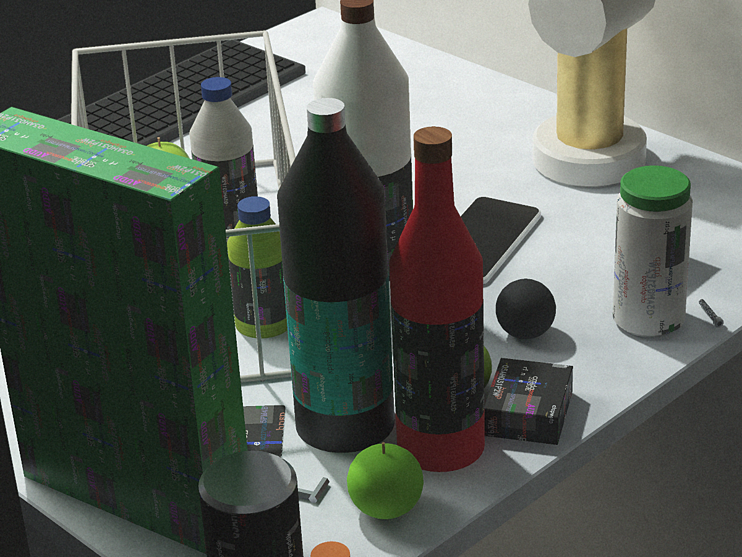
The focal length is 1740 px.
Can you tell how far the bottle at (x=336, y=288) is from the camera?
Along the camera's viewing axis, the bottle at (x=336, y=288) is 1.42 m out.
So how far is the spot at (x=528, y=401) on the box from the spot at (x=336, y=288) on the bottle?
The vector from the spot at (x=528, y=401) on the box to the spot at (x=336, y=288) on the bottle has a length of 0.21 m.
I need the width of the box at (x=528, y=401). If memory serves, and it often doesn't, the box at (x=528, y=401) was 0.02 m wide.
The true width of the box at (x=528, y=401) is 0.07 m.
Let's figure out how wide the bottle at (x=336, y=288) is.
The width of the bottle at (x=336, y=288) is 0.09 m.
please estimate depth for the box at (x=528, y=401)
The camera sees the box at (x=528, y=401) at a depth of 1.51 m.
